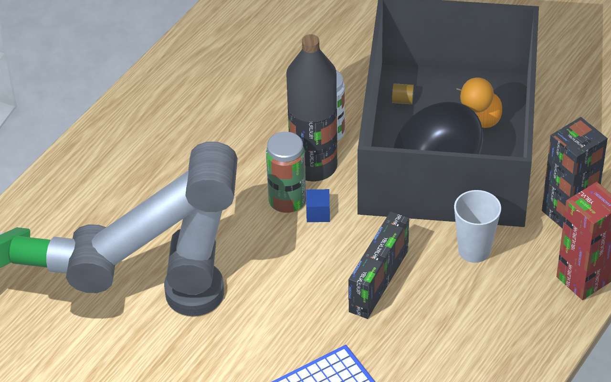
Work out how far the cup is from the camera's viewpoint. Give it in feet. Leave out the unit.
10
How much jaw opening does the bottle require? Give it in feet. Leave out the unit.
0.3
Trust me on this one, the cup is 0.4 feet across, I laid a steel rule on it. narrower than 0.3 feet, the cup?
Nope
